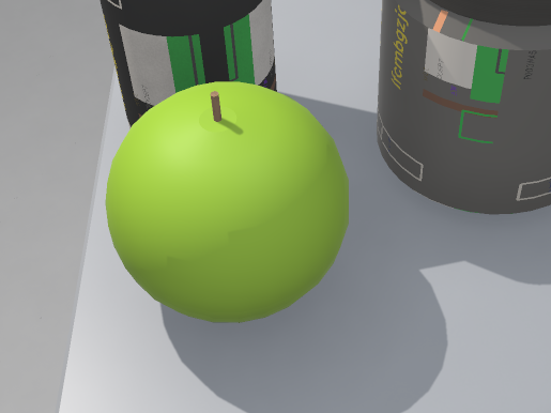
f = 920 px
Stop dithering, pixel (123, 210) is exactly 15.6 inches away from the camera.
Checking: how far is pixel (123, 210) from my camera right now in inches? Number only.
15.6
